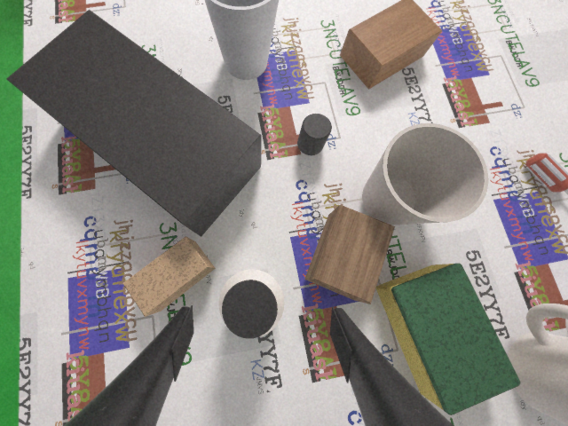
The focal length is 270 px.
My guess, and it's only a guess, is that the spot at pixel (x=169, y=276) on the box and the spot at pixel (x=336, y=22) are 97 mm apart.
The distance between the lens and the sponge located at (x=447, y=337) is 223 mm.
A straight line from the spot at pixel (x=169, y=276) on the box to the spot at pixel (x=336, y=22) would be 340 mm long.
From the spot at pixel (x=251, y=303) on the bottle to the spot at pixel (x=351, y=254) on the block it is 108 mm.
